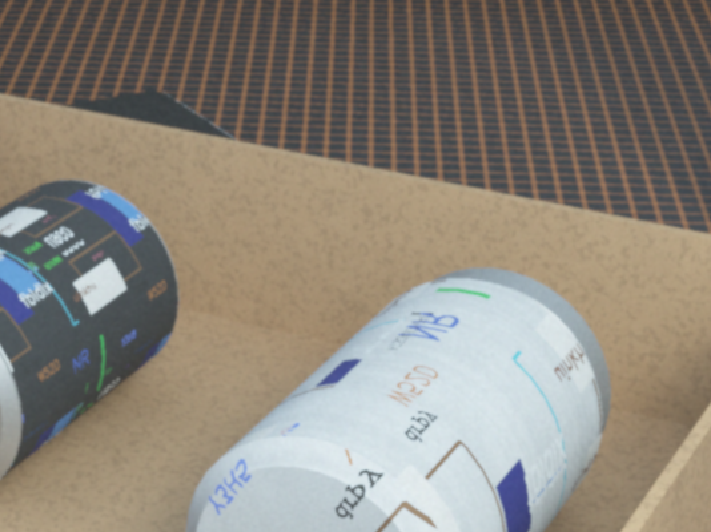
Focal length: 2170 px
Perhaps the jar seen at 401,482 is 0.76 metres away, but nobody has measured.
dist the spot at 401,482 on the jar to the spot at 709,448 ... 0.1 metres.
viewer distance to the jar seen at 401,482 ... 0.57 metres.
